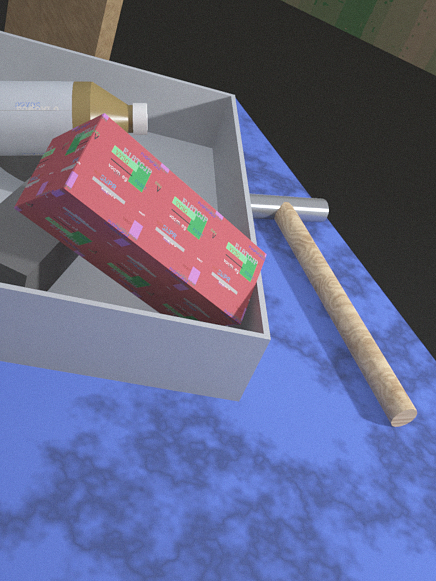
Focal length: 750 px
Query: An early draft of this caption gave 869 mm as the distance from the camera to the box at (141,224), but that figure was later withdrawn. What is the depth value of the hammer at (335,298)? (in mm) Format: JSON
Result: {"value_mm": 726}
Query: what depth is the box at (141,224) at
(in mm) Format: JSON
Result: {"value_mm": 546}
